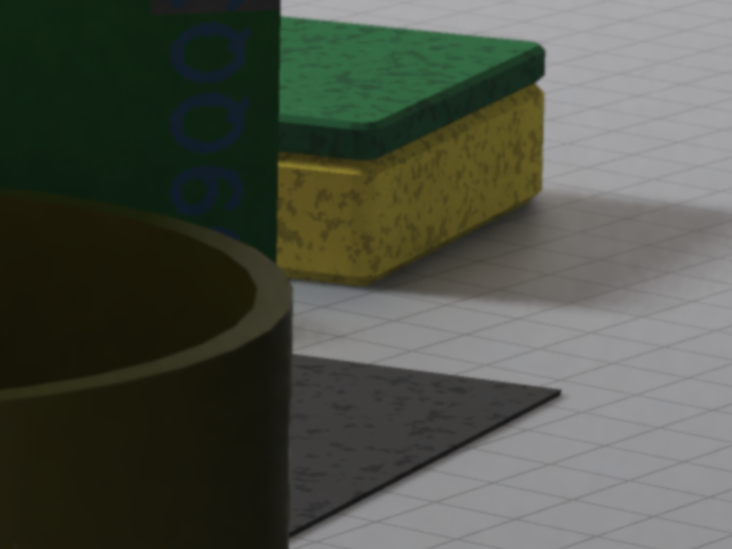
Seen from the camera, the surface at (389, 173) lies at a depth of 1.095 m.
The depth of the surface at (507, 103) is 1.14 m.
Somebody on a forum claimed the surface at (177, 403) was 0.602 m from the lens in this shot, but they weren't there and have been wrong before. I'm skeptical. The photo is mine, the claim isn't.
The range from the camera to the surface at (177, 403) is 0.57 m.
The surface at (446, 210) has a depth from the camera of 1.118 m.
